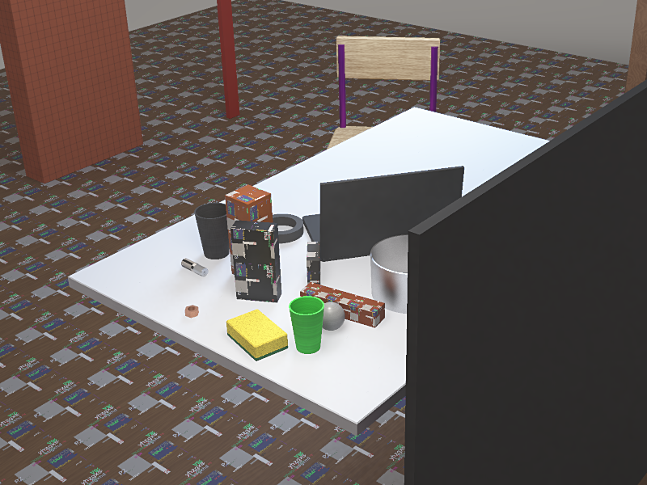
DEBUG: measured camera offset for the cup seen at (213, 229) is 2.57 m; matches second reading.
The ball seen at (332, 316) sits 2.25 m from the camera.
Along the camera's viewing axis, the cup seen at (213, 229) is 2.57 m out.
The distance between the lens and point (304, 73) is 7.5 m.
